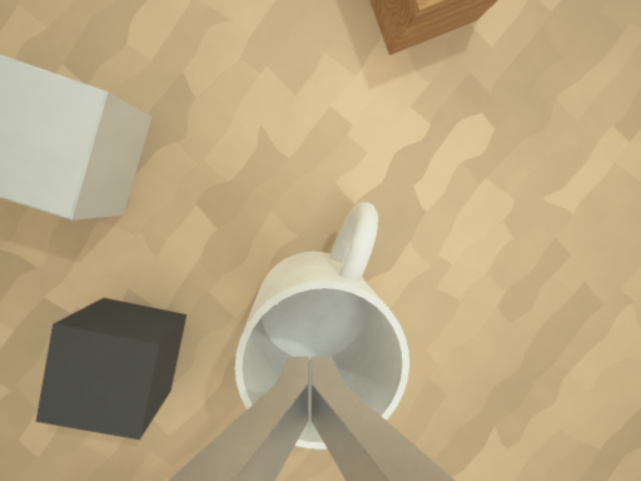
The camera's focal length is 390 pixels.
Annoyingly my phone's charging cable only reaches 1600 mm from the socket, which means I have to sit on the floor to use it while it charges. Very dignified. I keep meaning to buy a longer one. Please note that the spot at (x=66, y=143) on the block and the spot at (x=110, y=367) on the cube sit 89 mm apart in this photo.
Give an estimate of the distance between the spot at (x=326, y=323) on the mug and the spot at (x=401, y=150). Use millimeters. 97
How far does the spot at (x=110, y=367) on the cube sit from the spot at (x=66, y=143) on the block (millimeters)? 89
